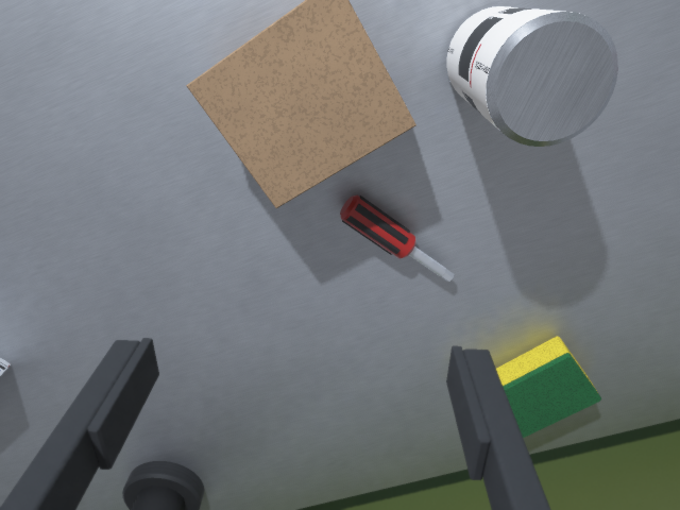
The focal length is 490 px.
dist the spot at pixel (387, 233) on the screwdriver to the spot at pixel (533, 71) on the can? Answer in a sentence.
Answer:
Taking depth into account, the spot at pixel (387, 233) on the screwdriver and the spot at pixel (533, 71) on the can are 0.179 m apart.
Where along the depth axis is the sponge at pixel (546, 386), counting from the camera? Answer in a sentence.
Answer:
The camera depth at the sponge at pixel (546, 386) is 0.46 m.
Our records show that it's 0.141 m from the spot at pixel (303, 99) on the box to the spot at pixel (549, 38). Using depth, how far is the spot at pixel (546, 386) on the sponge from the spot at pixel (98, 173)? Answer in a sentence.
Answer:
Going straight from the spot at pixel (546, 386) on the sponge to the spot at pixel (98, 173) covers 0.439 m.
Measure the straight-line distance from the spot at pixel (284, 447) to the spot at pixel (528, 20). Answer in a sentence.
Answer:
The spot at pixel (284, 447) and the spot at pixel (528, 20) are 0.478 m apart.
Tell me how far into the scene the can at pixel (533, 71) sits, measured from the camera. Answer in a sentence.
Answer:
In camera coordinates, the can at pixel (533, 71) has a depth of 0.244 m.
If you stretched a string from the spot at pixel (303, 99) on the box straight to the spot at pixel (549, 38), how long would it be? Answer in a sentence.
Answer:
Taking depth into account, the spot at pixel (303, 99) on the box and the spot at pixel (549, 38) are 0.141 m apart.
